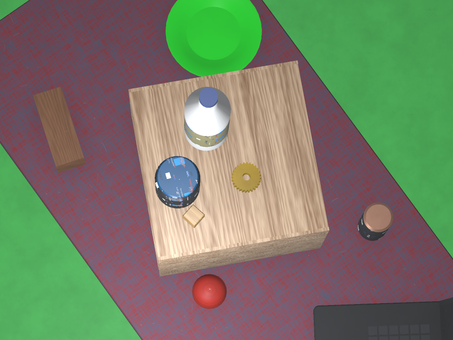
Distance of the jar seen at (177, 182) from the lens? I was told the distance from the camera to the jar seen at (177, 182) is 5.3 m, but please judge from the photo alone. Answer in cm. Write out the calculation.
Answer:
Actual span ≈ 7.3 cm
Edge pixels: (155, 182), (199, 182)
Apparent span = 199 − 155 = 44 px
Focal length ≈ 2300 px
Depth = focal length × actual span ÷ apparent span = 2300 × 7.3 ÷ 44 = 381.6 cm
